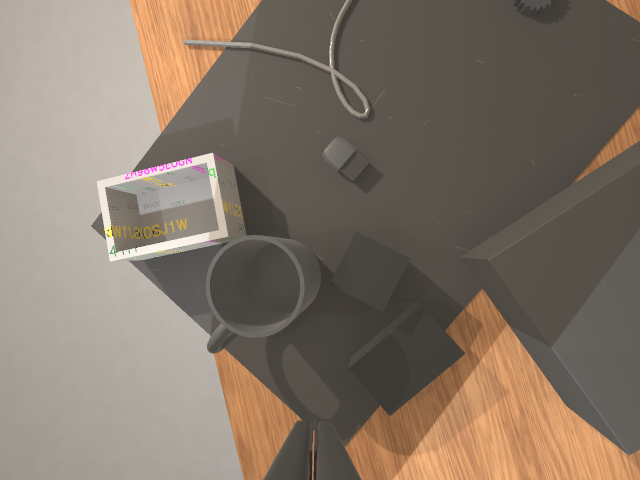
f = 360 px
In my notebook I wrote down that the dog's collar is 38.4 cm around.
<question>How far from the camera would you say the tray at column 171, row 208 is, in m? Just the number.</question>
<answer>0.341</answer>
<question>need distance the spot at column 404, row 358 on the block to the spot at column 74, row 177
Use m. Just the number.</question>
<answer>1.49</answer>
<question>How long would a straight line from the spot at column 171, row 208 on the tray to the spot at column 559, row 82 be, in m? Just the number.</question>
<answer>0.362</answer>
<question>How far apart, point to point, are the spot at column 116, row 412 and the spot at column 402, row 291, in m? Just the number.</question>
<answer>1.402</answer>
